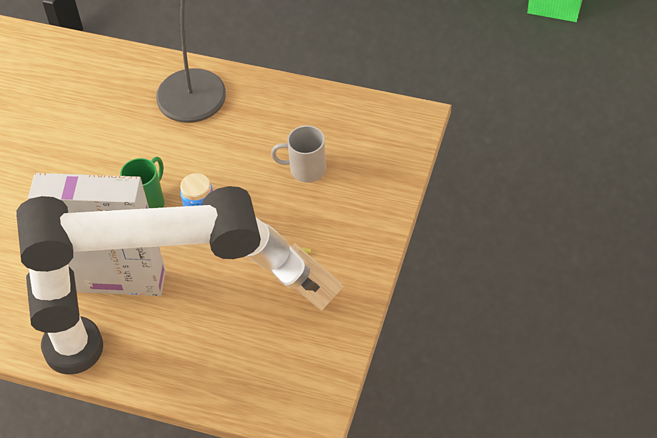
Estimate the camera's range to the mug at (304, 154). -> 2.5 m or so.
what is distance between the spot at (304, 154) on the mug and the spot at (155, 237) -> Approximately 0.52 m.
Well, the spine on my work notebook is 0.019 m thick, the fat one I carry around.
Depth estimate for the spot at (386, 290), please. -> It's about 2.41 m away.
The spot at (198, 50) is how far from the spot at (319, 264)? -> That's roughly 1.8 m.
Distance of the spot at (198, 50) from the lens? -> Somewhere near 3.97 m.
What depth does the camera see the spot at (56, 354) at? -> It's 2.31 m away.
